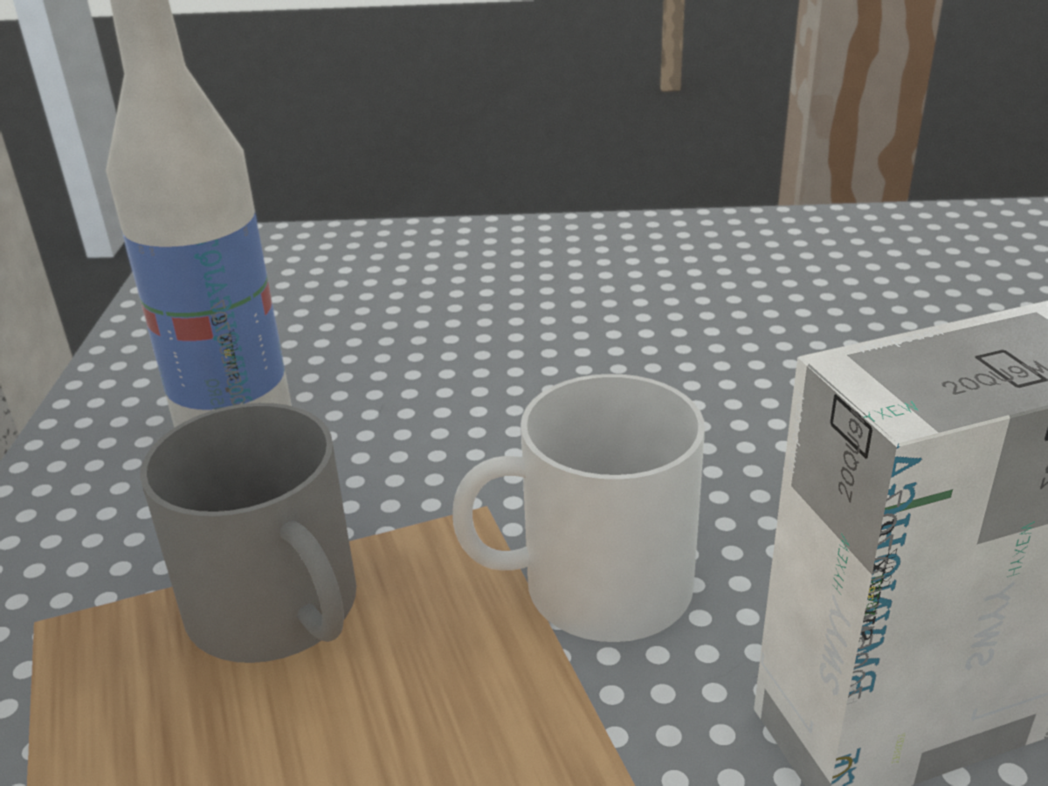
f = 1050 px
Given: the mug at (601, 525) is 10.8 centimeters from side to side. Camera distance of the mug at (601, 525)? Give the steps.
Actual span ≈ 10.8 cm (from the question)
Edge pixels: (455, 496), (697, 514)
Span in the image = √((697 - 455)² + (514 - 496)²) = 243 px
Distance from the camera = focal length × actual span / span in the image = 1050 × 10.8 / 243 = 46.7 cm
